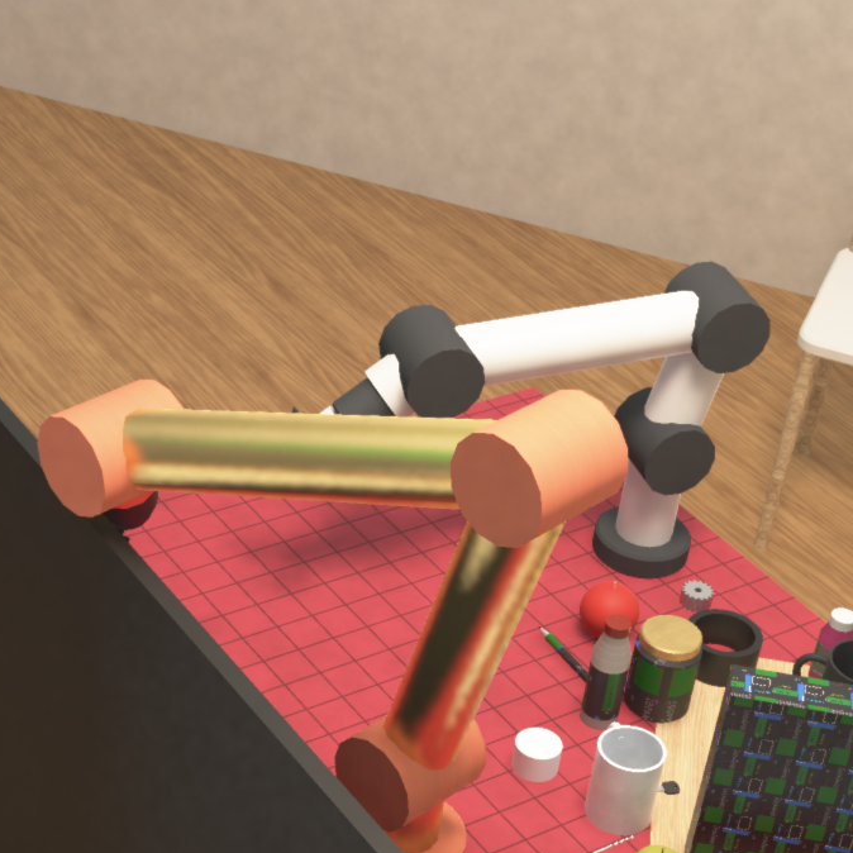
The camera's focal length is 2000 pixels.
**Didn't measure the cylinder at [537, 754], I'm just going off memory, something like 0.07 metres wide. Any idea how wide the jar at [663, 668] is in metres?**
0.08 metres

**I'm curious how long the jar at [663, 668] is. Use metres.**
0.13 metres

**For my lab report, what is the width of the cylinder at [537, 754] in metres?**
0.05 metres

